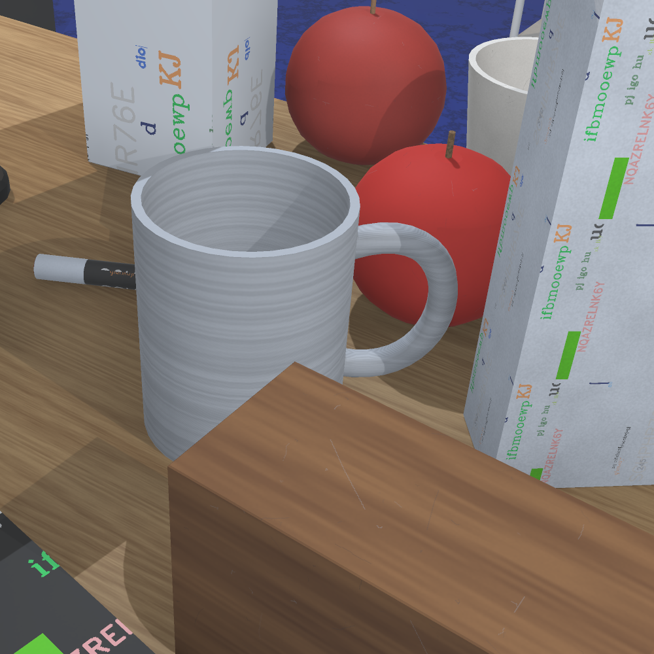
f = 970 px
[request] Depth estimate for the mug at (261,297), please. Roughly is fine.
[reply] around 0.27 meters
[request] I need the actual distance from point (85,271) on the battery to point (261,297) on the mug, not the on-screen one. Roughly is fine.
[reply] around 0.14 meters
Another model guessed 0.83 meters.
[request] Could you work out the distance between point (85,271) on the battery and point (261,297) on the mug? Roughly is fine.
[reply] around 0.14 meters
